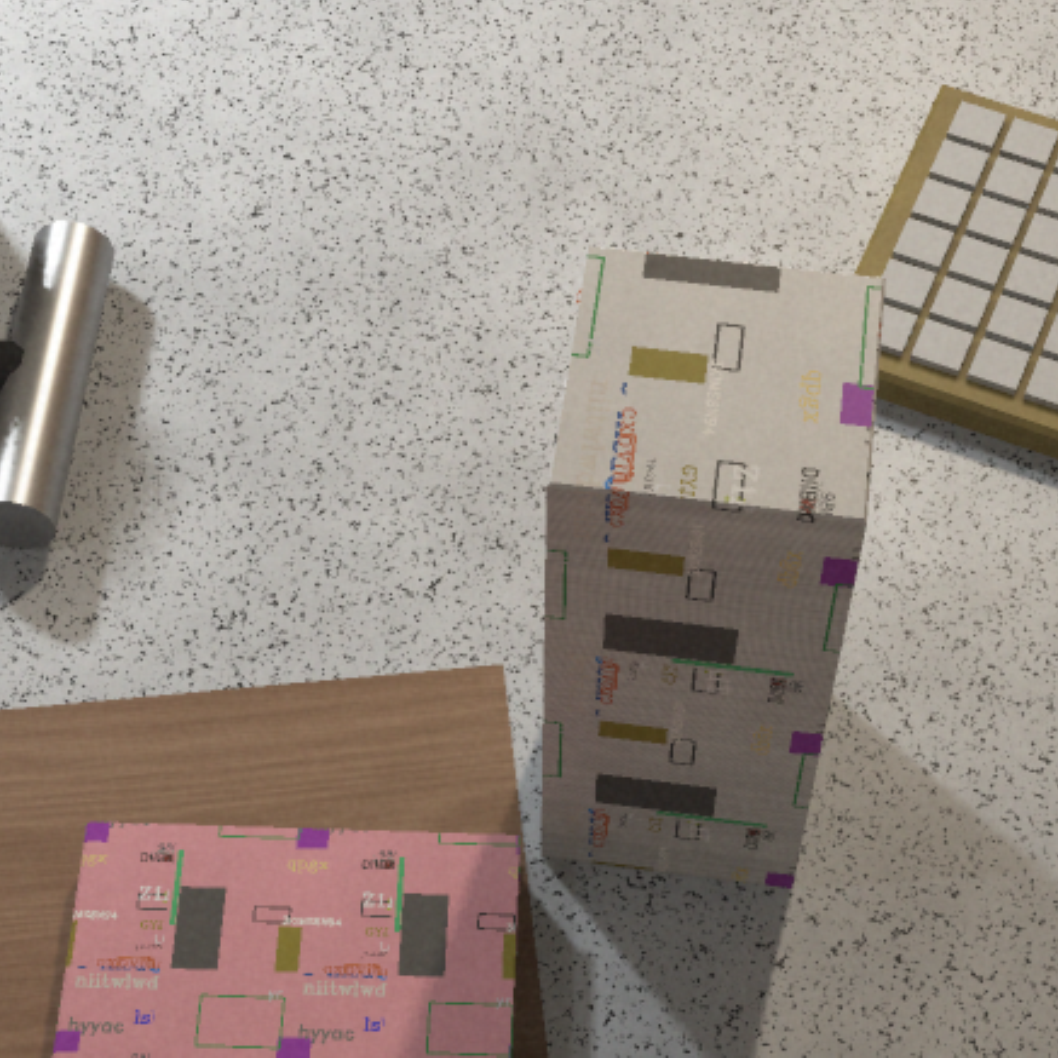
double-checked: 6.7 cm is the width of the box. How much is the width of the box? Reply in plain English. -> 6.7 cm
